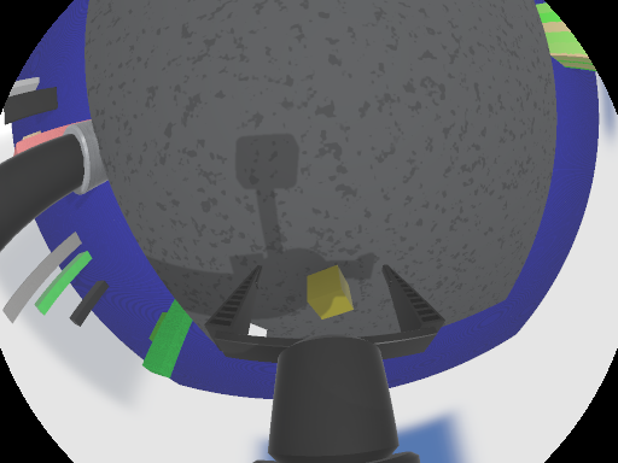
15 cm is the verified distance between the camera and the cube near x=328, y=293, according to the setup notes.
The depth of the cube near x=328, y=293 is 15 cm.
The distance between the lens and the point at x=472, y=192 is 14 cm.
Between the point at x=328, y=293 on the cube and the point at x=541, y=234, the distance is 240 cm.
